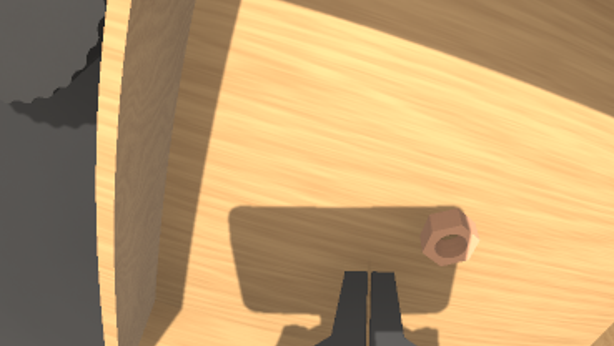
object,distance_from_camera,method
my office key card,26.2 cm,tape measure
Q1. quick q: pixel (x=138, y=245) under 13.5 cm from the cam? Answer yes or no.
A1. Yes.

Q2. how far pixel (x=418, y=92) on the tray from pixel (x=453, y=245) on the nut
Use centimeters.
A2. 4.5

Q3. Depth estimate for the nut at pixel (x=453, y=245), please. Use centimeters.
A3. 12.2

